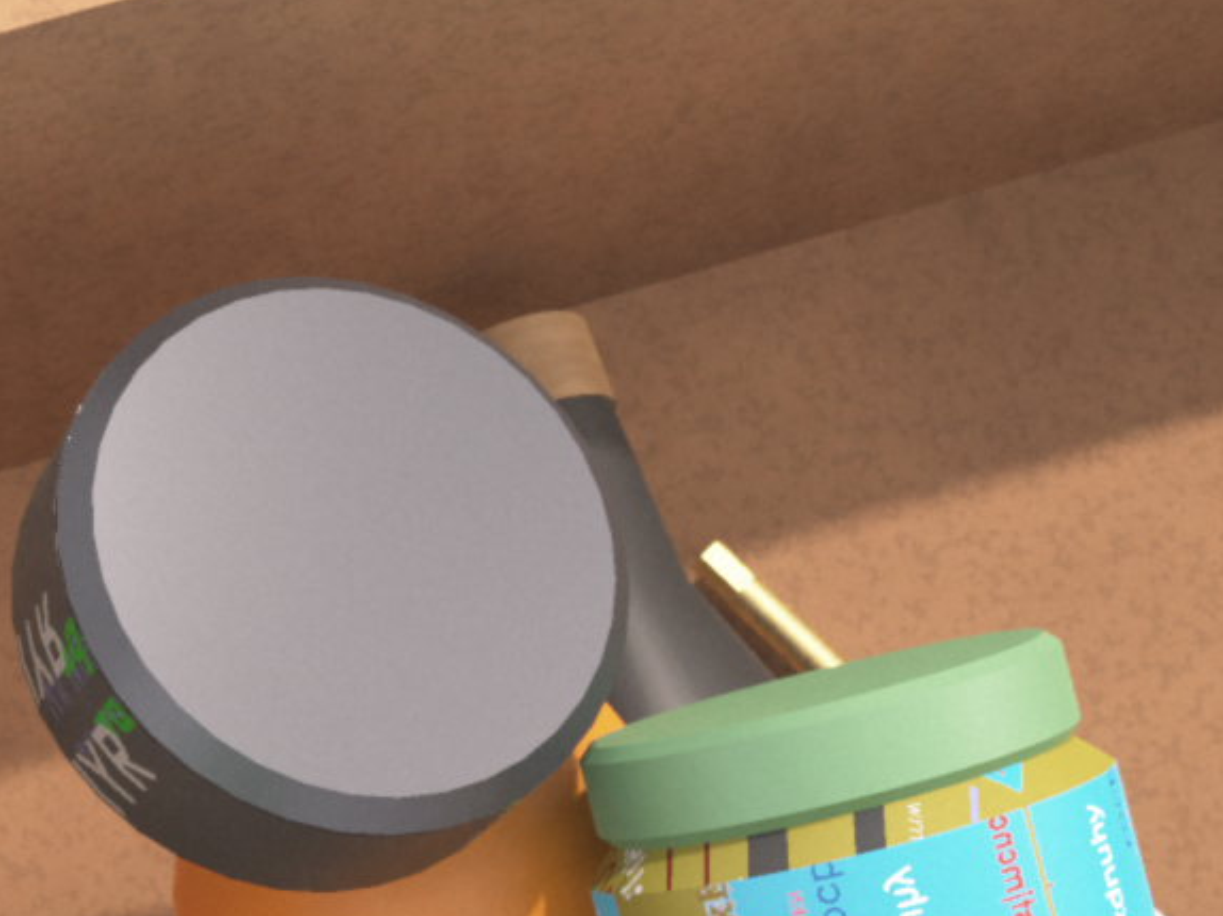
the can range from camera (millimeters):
429
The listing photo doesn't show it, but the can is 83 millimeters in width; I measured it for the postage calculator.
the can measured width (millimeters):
83
